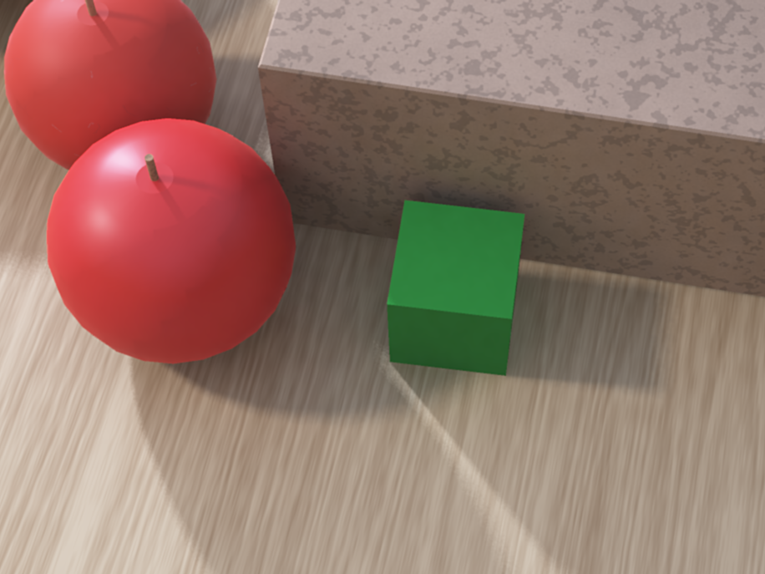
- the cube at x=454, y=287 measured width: 38 mm
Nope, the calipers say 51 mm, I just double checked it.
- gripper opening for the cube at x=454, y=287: 51 mm
